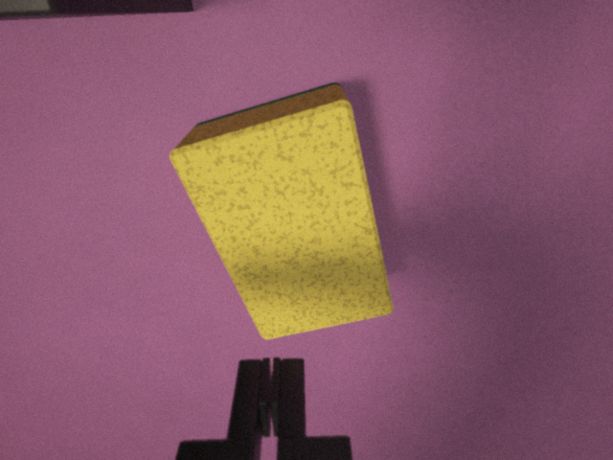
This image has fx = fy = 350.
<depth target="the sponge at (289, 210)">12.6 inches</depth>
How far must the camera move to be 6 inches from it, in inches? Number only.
6.6
